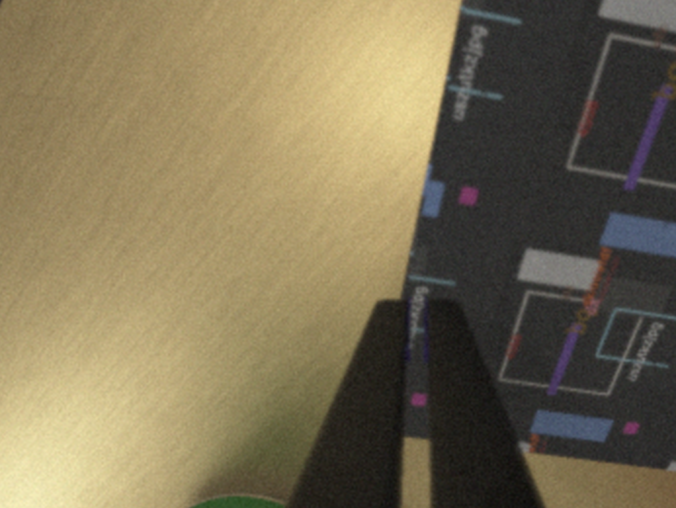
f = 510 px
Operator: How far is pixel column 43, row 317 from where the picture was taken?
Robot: It's about 161 mm away.
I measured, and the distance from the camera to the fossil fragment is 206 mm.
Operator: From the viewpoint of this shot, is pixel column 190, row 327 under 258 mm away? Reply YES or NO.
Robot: YES
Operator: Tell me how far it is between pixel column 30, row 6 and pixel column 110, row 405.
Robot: Close to 114 mm.
